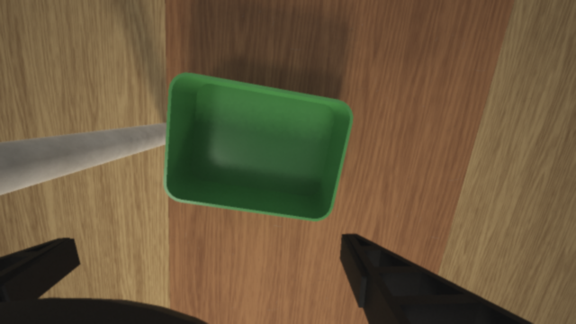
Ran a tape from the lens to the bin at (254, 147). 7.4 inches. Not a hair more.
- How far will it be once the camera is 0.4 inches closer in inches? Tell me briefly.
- That would be 7 inches.
